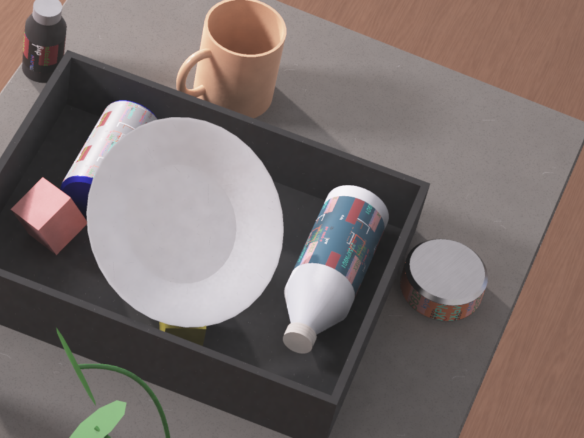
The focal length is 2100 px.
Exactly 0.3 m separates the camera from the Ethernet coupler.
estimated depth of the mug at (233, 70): 2.2 m.
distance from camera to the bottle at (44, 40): 2.2 m.
